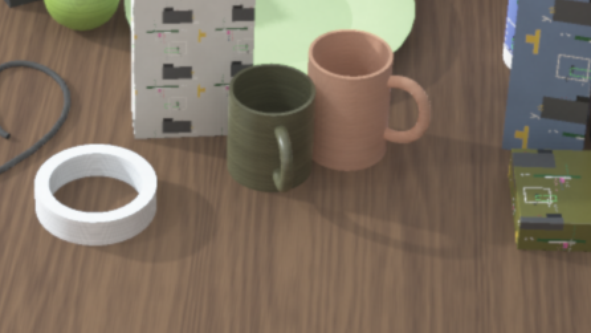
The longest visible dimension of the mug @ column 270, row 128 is 0.3 feet.
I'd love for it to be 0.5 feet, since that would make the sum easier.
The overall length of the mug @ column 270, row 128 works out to 0.3 feet.
